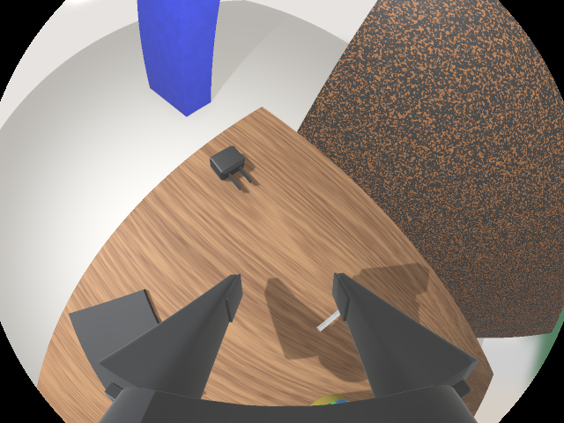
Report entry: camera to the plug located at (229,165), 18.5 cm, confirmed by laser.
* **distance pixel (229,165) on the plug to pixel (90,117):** 205.6 cm
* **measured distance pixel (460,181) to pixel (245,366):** 62.1 cm
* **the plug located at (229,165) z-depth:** 18.5 cm
